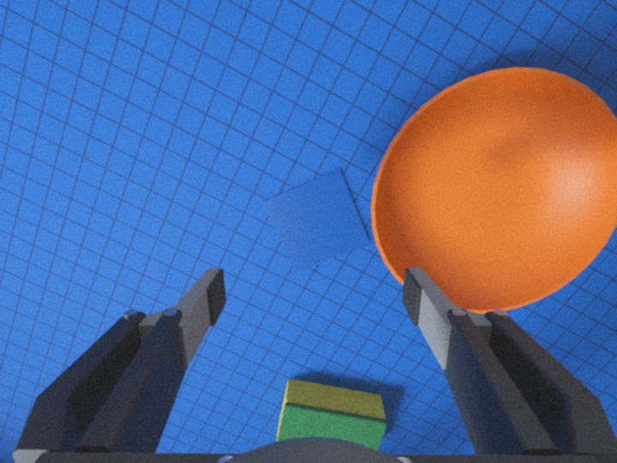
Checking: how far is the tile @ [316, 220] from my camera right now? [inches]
11.7 in.
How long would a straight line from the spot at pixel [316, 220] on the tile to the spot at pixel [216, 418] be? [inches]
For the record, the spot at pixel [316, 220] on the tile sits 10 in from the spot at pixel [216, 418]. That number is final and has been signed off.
10 in.
